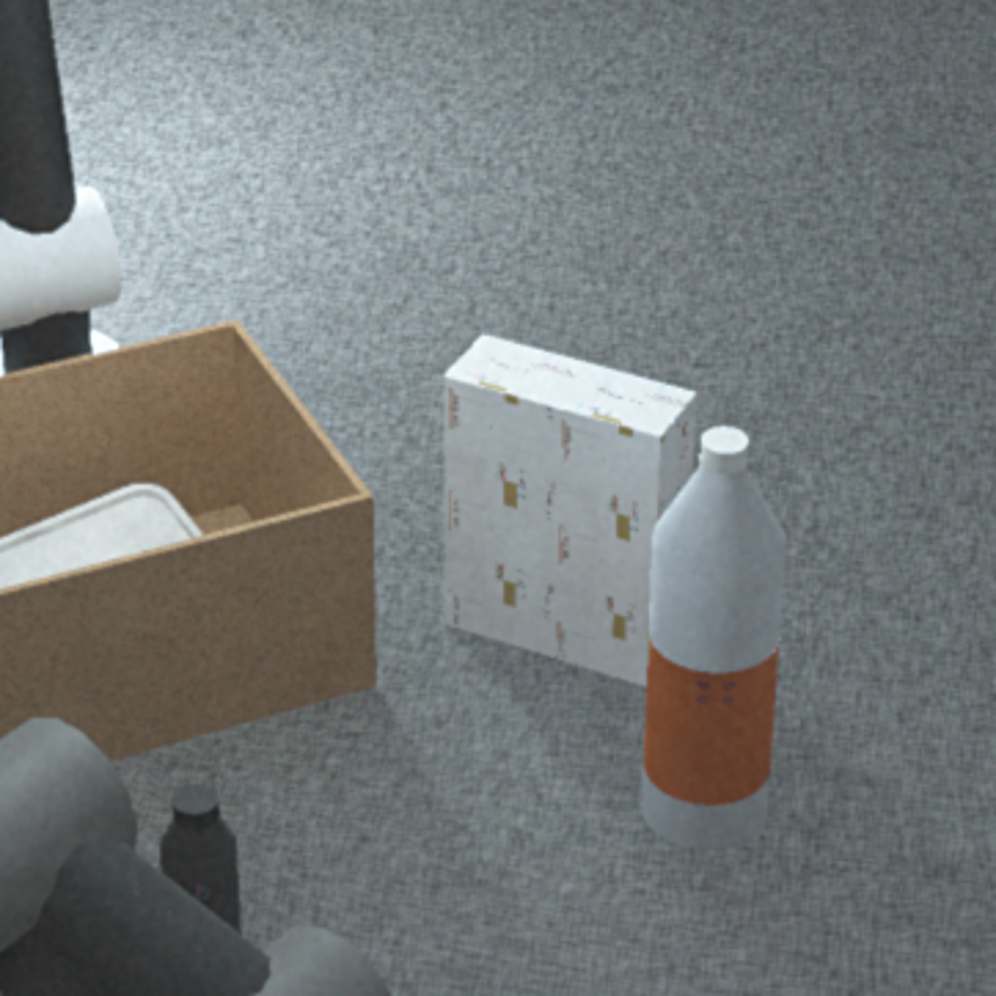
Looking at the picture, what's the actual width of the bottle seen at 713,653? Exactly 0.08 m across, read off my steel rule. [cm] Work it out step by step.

Actual size ≈ 8.0 cm (as stated)
No estimate is needed, so the answer is 8.0 cm.
